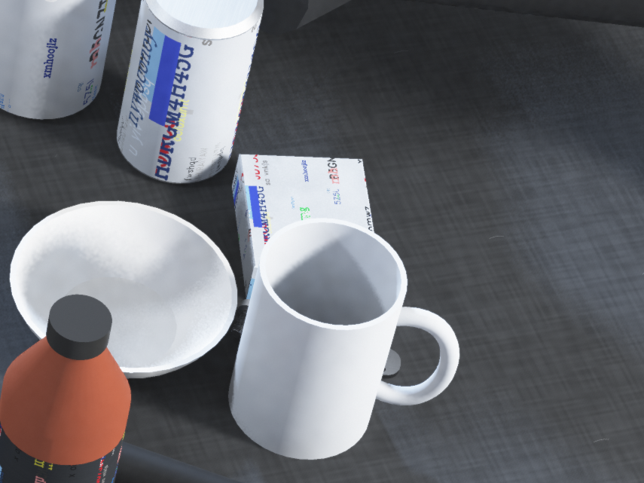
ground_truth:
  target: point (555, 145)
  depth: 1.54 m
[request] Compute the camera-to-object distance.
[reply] 1.54 m
